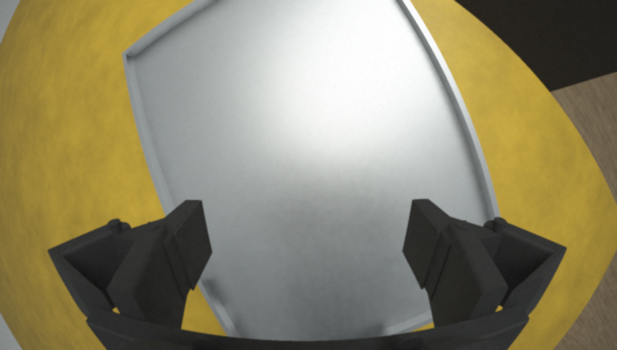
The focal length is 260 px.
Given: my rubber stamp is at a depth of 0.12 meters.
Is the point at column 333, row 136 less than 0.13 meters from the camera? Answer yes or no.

no

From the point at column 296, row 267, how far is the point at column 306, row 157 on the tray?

roughly 0.076 meters

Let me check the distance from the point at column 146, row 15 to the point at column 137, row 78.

roughly 0.067 meters

